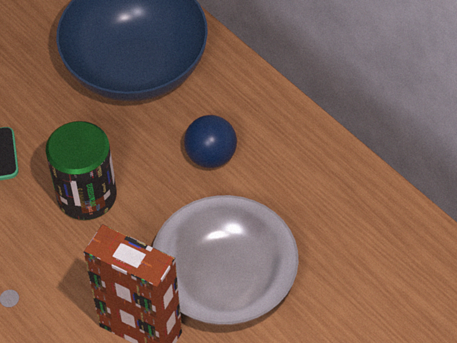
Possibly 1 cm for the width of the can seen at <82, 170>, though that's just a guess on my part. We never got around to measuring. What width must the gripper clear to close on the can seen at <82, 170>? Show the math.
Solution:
Distance from the camera ≈ 149.5 cm
Endpoints: (51, 176), (112, 164)
Size in the image = √((112 − 51)² + (176 − 164)²) = 62 px
Focal length ≈ 1290 px
Actual size = distance from the camera × size in the image ÷ focal length = 149.5 × 62 ÷ 1290 = 7.2 cm
